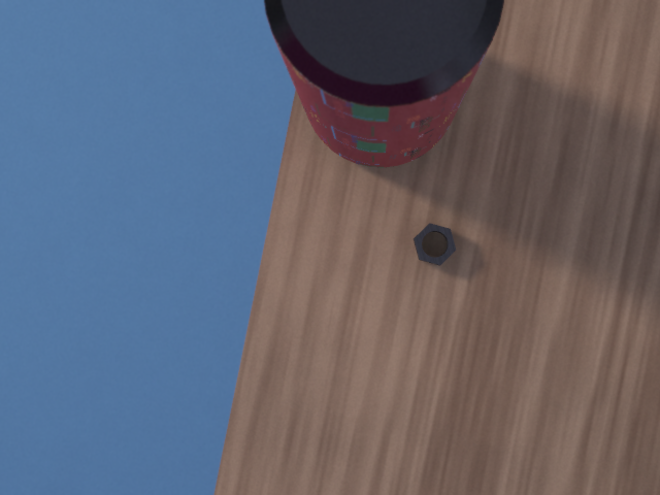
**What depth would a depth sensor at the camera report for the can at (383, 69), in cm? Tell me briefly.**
Maybe 21.8 cm.

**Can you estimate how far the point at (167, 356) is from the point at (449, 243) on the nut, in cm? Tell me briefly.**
Roughly 76.3 cm.

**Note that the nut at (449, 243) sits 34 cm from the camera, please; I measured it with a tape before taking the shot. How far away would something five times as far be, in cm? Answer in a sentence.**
Going by the figure you gave, it's 170 cm.

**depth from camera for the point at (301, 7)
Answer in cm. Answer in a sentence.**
That's 21.7 cm.

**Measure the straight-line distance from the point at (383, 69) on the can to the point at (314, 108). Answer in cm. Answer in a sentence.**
It comes to 5.2 cm.

